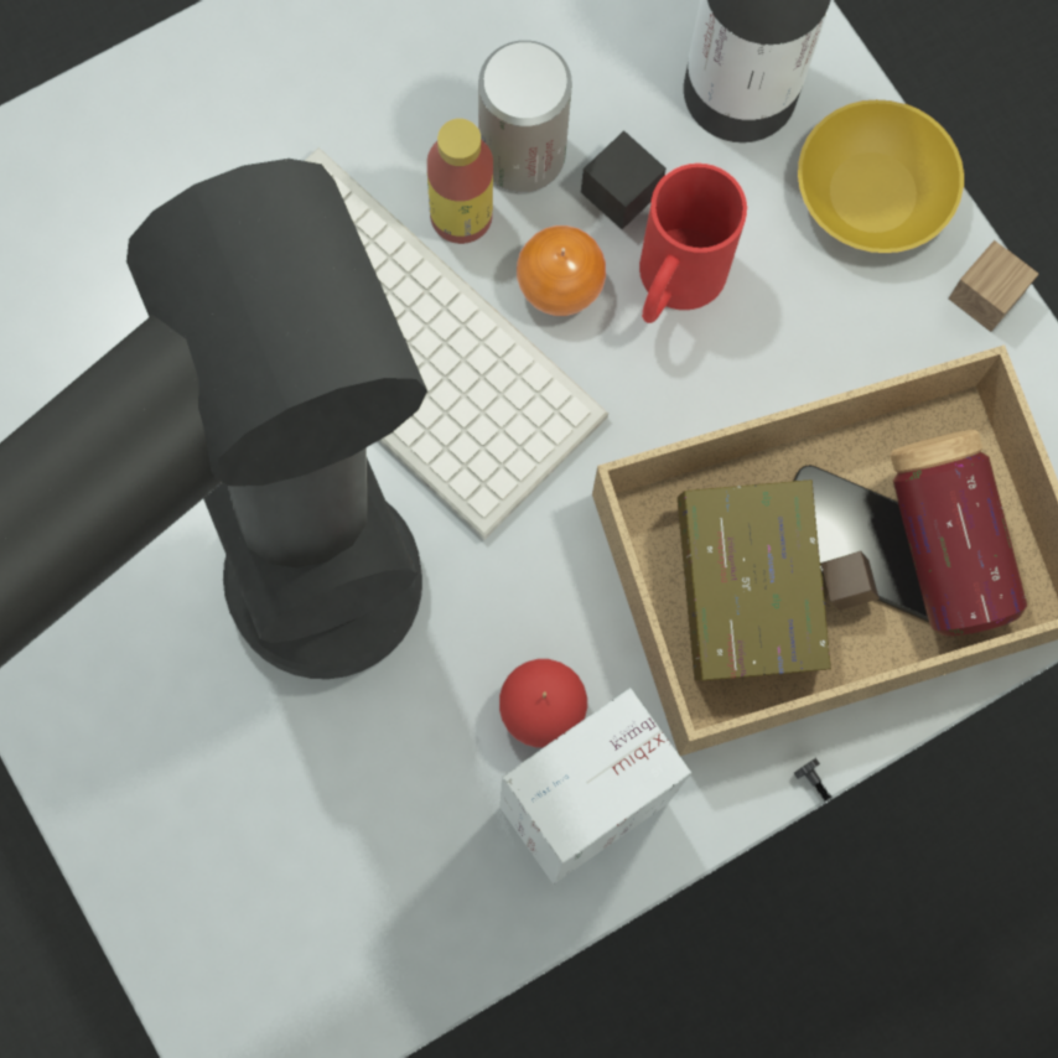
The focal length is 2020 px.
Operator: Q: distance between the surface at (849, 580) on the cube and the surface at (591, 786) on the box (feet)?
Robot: 0.9 feet.
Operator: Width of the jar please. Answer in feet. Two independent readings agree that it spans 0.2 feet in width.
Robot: 0.2 feet.
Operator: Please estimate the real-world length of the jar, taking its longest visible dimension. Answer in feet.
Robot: 0.4 feet.
